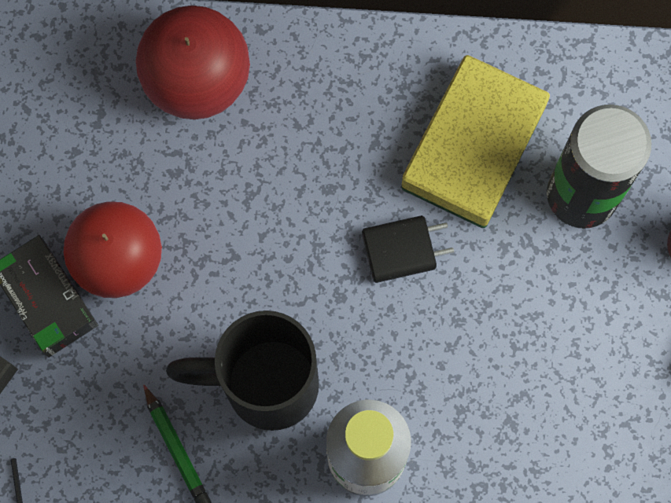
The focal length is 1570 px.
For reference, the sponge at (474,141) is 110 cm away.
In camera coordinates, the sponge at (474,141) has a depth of 110 cm.
